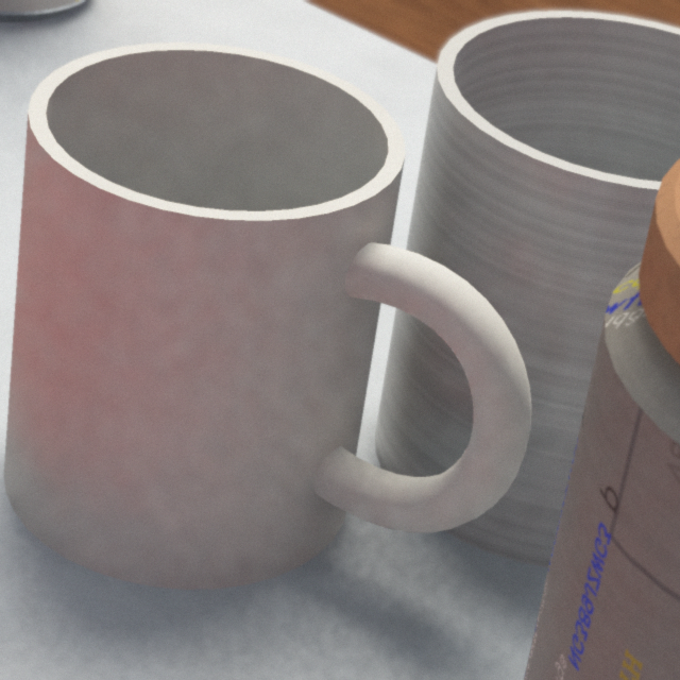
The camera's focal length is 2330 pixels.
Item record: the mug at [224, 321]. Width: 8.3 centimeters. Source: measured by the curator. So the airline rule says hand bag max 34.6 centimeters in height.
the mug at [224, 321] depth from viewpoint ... 36 centimeters
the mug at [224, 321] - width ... 8.3 centimeters
